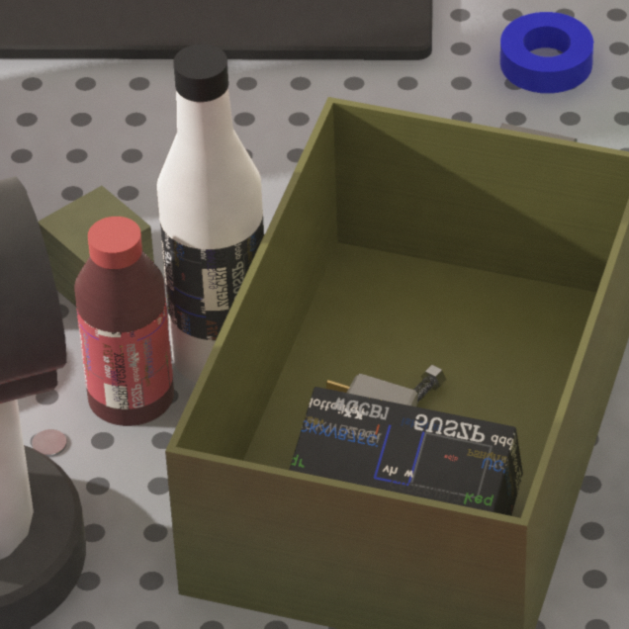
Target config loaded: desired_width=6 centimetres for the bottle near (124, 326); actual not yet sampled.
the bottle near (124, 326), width about 5 centimetres
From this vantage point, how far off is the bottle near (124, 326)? about 172 centimetres
